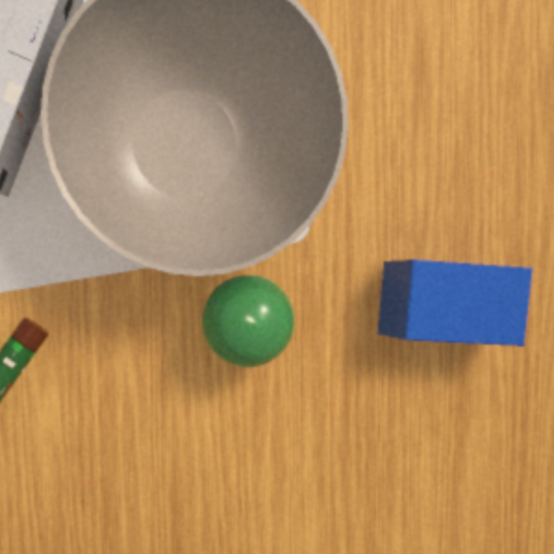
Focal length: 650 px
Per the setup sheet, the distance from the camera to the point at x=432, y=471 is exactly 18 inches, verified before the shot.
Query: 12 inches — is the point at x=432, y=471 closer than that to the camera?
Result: no
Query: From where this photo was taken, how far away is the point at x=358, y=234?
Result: 17 inches from the camera.
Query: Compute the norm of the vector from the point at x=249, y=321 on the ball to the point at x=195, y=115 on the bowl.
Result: 5 inches
